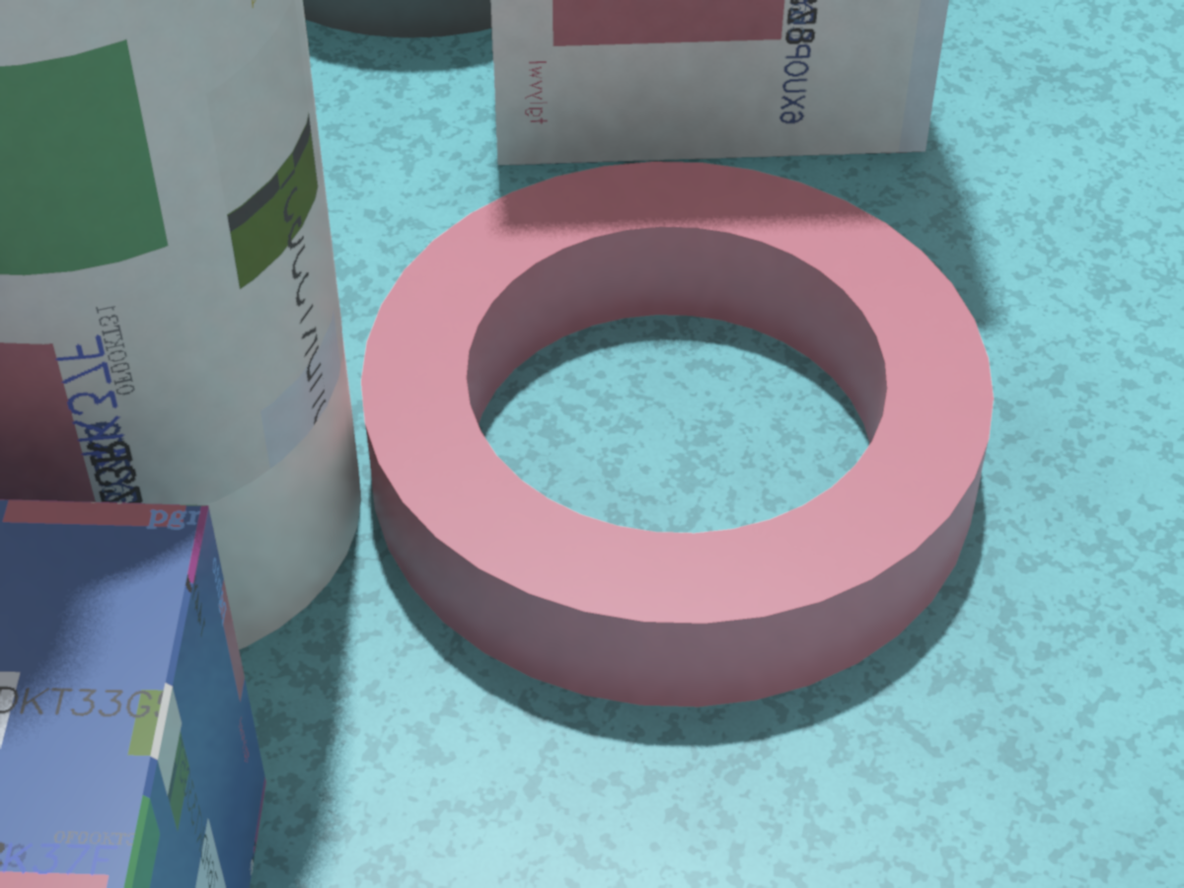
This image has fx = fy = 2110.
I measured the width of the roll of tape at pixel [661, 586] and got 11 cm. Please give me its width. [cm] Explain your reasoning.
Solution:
True size = 11.0 cm (as stated)
So the width is 11.0 cm.
